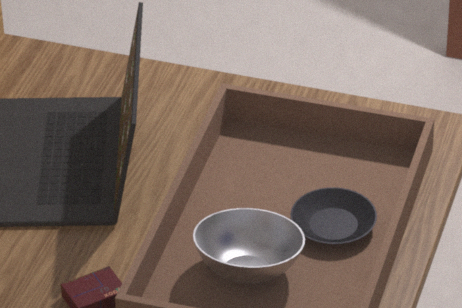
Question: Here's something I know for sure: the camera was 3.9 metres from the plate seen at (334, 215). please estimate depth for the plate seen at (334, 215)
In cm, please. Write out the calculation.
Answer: Distance from the camera ≈ 390.0 cm (from the question)
There's nothing to calculate: the depth is 390.0 cm.
